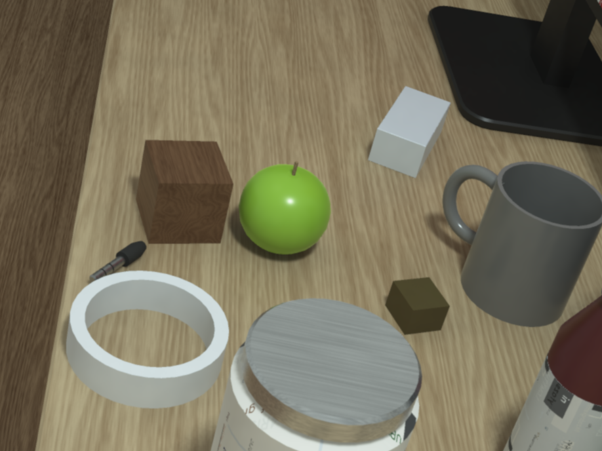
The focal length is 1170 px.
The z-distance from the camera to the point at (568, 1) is 1.043 m.
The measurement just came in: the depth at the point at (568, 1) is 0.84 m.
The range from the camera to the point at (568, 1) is 0.84 m.
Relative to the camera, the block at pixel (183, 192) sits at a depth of 0.614 m.
